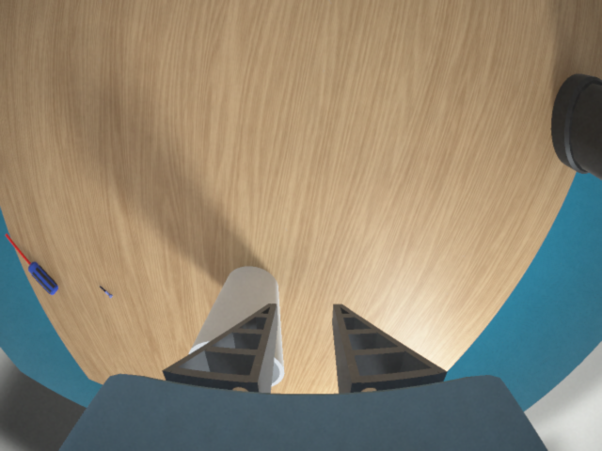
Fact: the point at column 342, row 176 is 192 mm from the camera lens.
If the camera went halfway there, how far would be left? 96 mm
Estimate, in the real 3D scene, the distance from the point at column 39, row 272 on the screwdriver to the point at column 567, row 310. approx. 2955 mm
